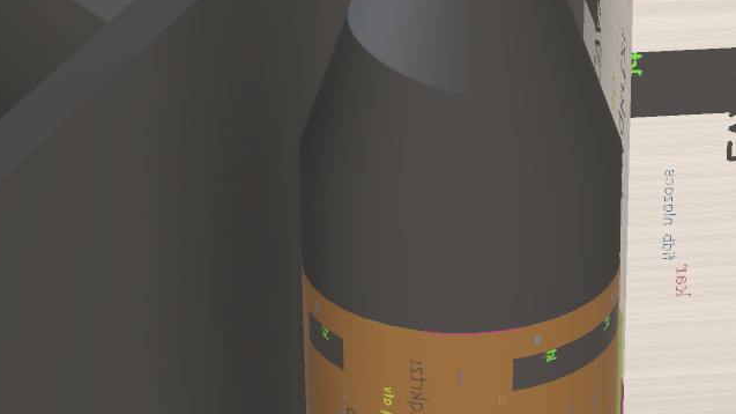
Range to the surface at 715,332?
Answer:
682mm
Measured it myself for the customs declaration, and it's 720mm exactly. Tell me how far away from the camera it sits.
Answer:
720mm
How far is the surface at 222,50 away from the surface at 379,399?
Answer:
74mm
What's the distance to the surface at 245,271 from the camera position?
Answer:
618mm
